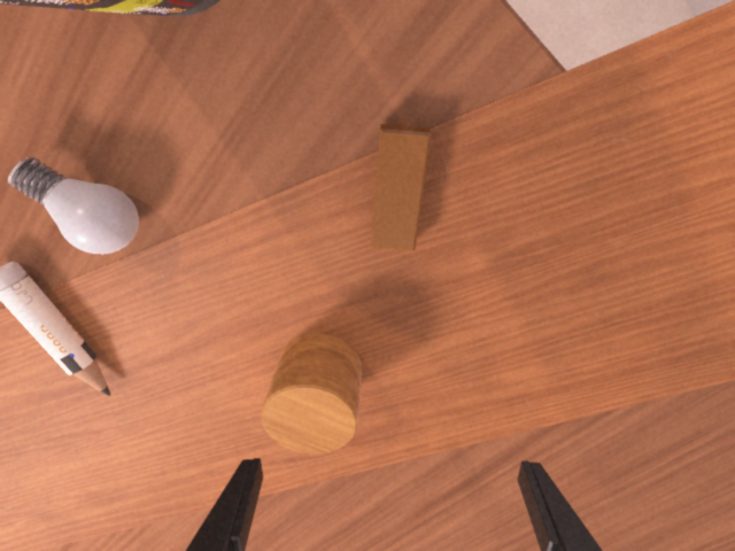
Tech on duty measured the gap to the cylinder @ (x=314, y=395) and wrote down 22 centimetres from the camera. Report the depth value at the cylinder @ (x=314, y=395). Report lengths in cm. 22
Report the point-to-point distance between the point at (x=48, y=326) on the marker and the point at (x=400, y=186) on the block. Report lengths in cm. 21
